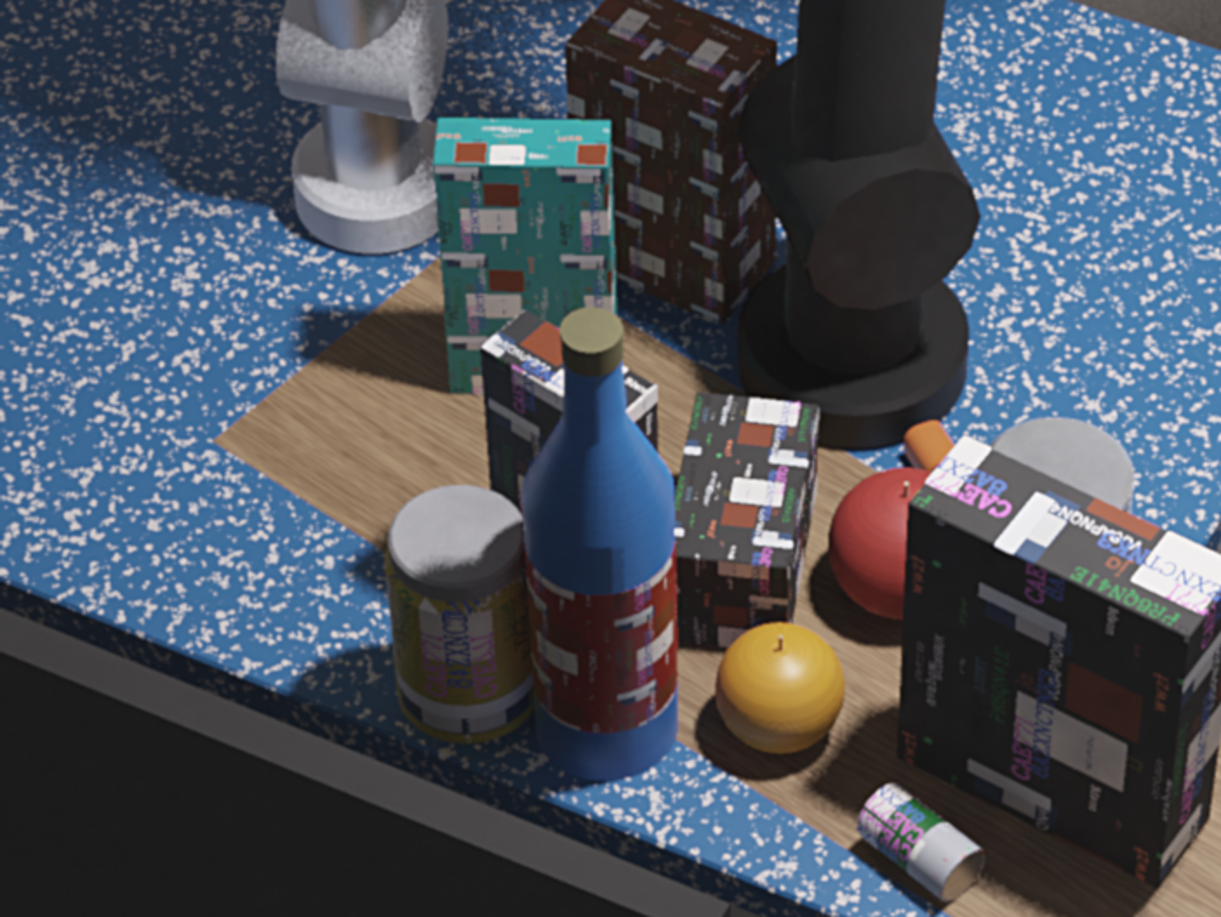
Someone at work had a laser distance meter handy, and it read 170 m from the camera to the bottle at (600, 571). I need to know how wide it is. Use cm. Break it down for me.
170 m can't be right, so I'll go by the picture.
Depth ≈ 212.6 cm
Opposite edges: (525, 546), (674, 542)
Apparent size = √((674 - 525)² + (546 - 542)²) = 149 px
Focal length ≈ 4250 px
True size = depth · apparent size / focal length = 212.6 · 149 / 4250 = 7.5 cm
